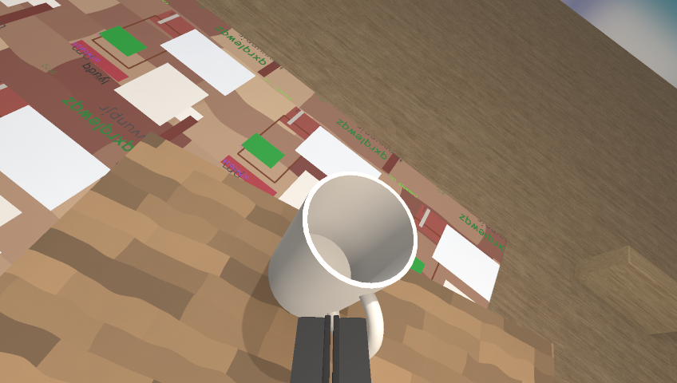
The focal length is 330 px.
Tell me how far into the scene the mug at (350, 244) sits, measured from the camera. 11.8 in.
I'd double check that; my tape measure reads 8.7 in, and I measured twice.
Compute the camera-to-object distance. 8.7 in.
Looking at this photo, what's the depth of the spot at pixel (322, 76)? 47.6 in.
